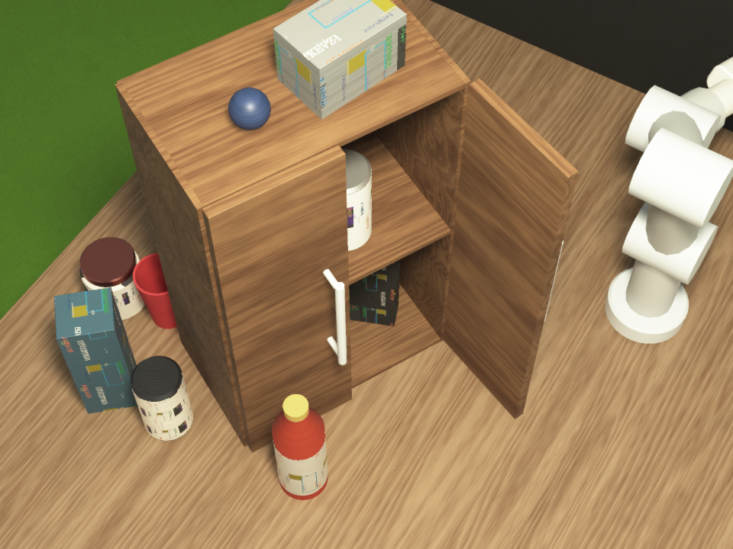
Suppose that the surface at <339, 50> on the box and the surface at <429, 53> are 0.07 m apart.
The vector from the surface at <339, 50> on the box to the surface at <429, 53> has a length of 0.07 m.
